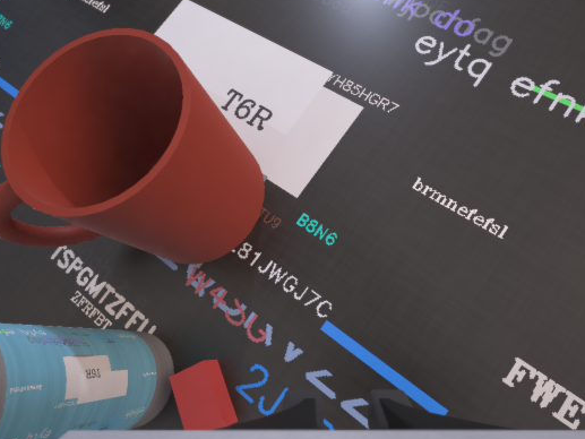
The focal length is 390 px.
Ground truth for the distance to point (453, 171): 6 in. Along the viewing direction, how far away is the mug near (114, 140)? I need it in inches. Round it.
approx. 6 in
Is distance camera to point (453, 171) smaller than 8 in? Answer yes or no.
yes
